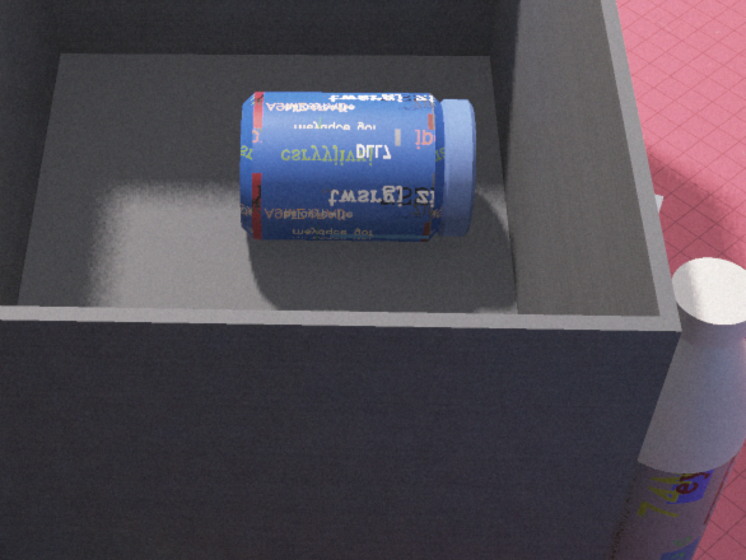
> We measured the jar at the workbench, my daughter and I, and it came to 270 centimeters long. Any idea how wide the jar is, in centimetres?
about 7.2 centimeters
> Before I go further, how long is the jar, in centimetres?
It looks closer to 11.2 centimeters, so I'd double-check that 270 centimeters.
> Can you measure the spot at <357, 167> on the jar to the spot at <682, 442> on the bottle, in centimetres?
about 23.1 centimeters
